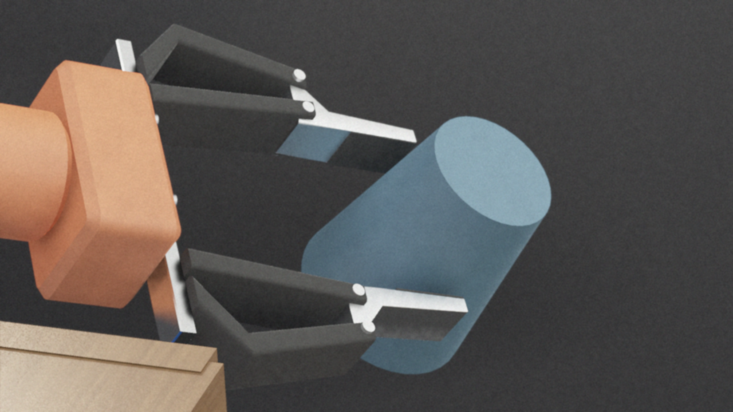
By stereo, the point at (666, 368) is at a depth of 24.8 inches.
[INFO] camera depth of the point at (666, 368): 24.8 inches.
